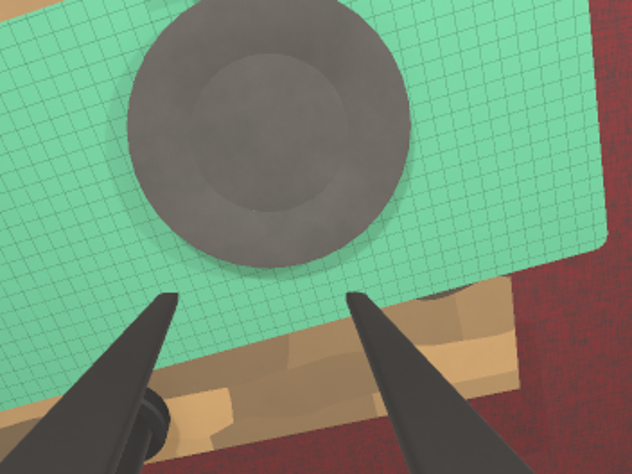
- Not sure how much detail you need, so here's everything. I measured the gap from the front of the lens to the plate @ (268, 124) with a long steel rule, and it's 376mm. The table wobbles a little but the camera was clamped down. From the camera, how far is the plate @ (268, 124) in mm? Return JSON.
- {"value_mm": 376}
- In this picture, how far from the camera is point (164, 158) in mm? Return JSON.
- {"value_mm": 369}
